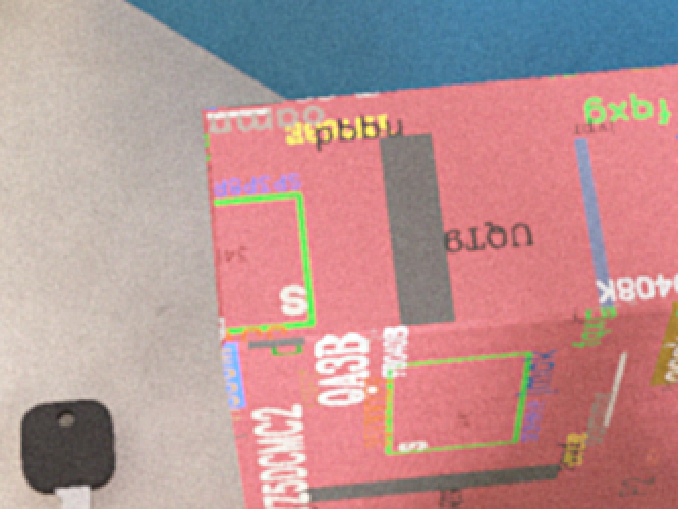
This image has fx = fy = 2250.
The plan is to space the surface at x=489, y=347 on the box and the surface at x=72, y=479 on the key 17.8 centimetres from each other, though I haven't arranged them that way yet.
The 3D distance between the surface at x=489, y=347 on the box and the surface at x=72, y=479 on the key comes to 18.8 centimetres.
